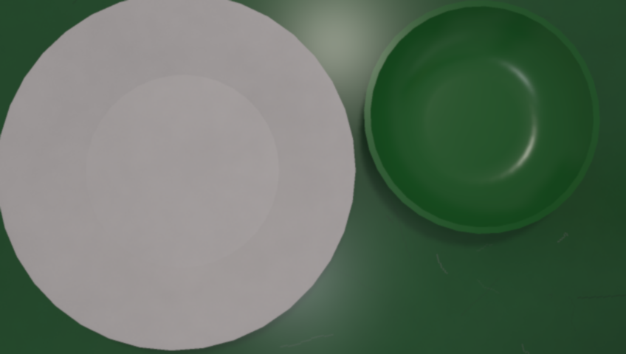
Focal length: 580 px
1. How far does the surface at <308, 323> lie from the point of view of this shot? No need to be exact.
The surface at <308, 323> sits 29 cm from the camera.
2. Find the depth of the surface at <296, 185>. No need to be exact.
The camera sees the surface at <296, 185> at a depth of 28 cm.
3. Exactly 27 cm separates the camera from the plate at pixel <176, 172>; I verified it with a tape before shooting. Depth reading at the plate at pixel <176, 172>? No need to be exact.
Measured from the camera, the plate at pixel <176, 172> is 27 cm away.
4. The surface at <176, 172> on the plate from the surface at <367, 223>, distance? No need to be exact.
Measured in 3D, the distance from the surface at <176, 172> on the plate to the surface at <367, 223> is 9 cm.
